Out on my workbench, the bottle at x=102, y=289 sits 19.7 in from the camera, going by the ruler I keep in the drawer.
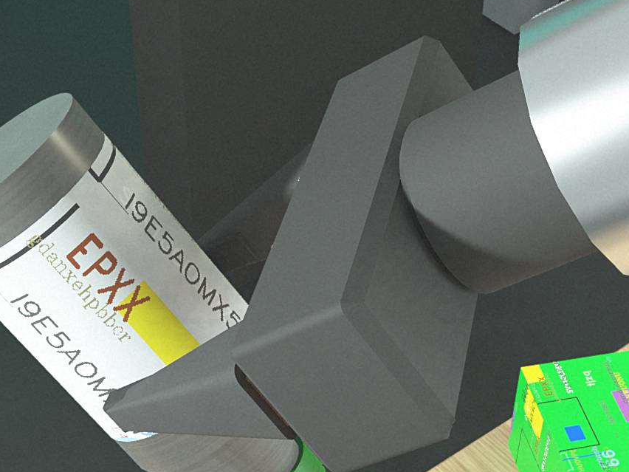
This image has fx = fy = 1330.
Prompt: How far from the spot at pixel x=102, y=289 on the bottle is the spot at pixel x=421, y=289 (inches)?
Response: 5.1

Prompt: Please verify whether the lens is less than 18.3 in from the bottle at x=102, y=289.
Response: no

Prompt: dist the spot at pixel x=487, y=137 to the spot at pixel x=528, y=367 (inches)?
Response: 22.8

